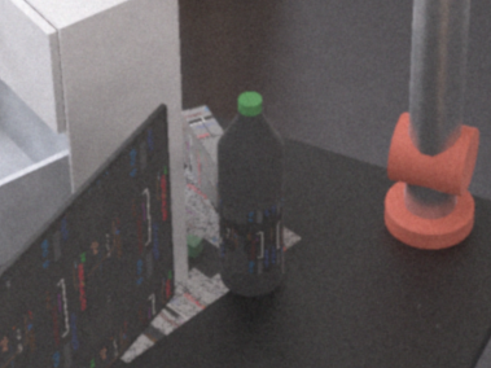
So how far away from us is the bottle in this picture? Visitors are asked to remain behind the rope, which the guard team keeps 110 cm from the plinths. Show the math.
Physical span ≈ 8.5 cm
Opposite edges: (218, 194), (283, 194)
Span in pixels = 283 - 218 = 65 px
Focal length ≈ 1890 px
Depth = focal length · physical span / span in pixels = 1890 · 8.5 / 65 = 247.2 cm
